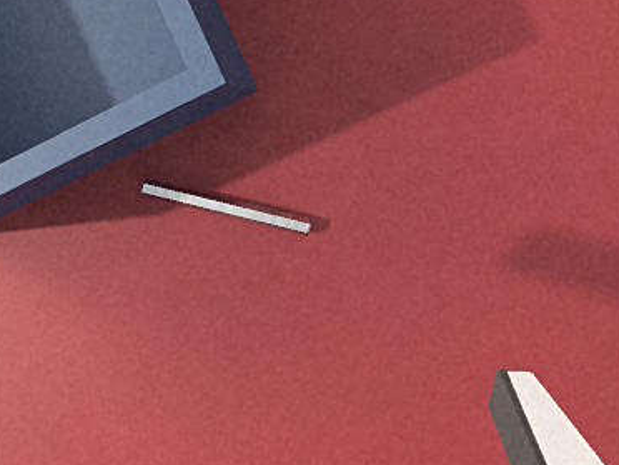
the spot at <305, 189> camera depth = 192 mm
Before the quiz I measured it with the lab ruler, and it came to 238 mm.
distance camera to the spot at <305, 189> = 238 mm
